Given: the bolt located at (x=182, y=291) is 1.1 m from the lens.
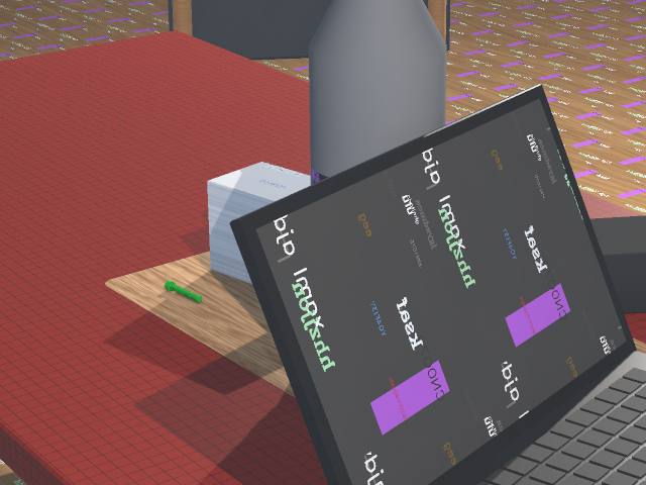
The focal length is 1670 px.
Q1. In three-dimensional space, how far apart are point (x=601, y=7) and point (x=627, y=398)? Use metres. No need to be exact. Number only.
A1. 3.74

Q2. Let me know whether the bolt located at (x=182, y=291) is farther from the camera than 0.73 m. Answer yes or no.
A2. yes

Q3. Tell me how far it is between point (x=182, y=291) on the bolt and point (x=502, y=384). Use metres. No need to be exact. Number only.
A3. 0.28

